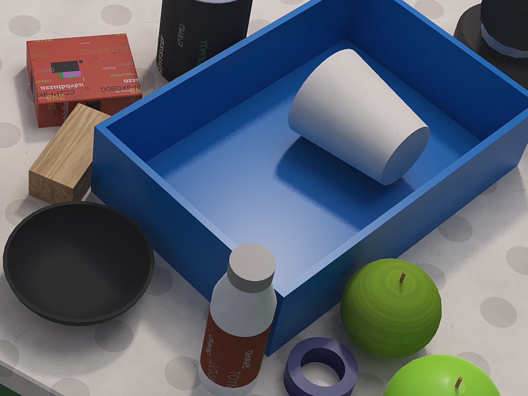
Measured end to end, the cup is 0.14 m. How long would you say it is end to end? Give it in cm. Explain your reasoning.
Actual span ≈ 14.0 cm (from the question)
There's nothing to calculate: the length is 14.0 cm.
